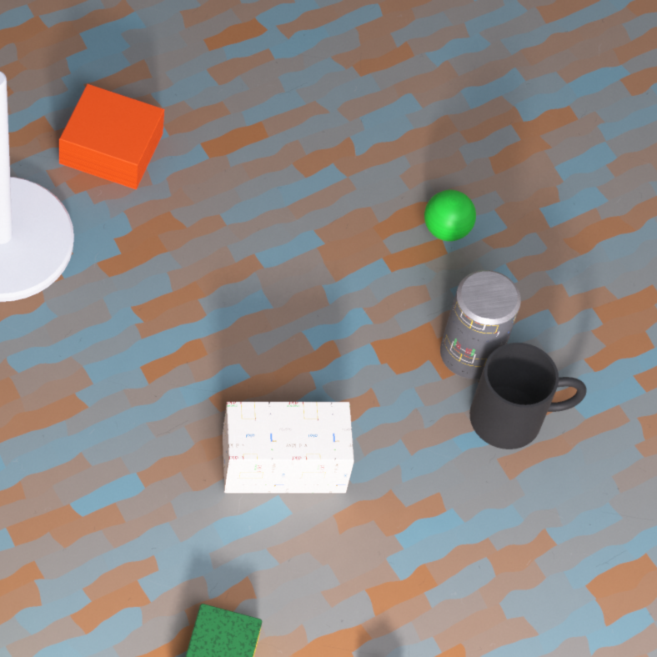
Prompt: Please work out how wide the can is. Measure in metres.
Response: 0.06m

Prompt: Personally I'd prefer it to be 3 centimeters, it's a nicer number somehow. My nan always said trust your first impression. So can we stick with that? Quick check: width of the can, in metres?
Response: 0.06m

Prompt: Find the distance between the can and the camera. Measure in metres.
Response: 2.19m

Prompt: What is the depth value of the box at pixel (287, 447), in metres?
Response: 2.16m

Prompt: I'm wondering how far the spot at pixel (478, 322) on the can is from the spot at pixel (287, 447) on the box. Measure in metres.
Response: 0.24m

